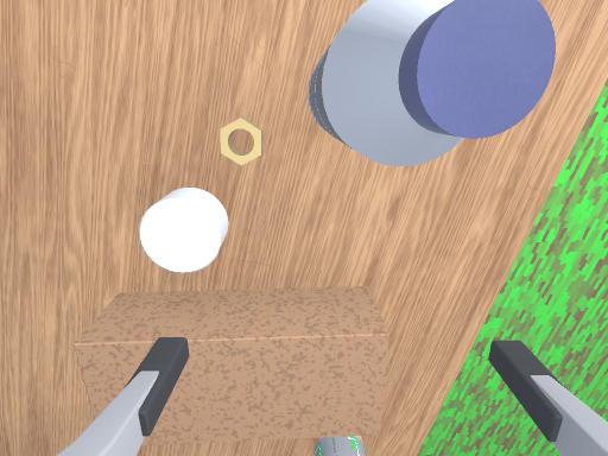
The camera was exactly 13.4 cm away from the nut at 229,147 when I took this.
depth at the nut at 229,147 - 13.4 cm
